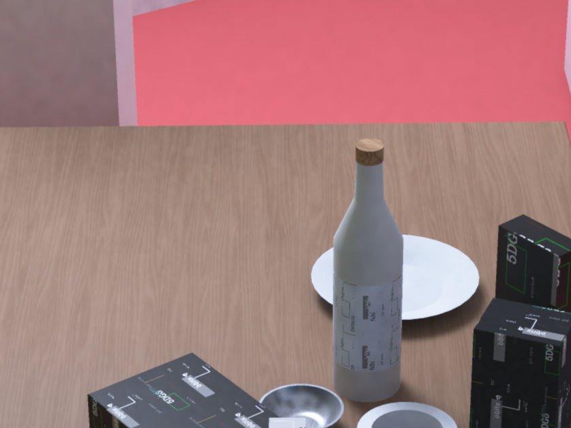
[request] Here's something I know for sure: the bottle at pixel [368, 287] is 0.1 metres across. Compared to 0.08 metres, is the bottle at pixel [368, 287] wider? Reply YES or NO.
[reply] YES
